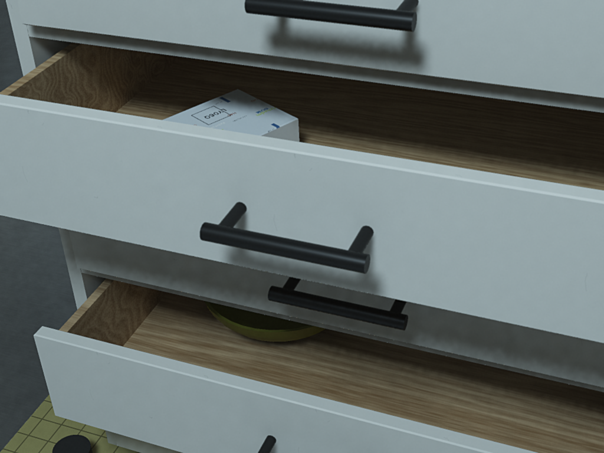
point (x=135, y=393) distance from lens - 724 mm
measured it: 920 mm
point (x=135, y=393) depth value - 920 mm
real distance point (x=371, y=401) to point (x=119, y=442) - 340 mm
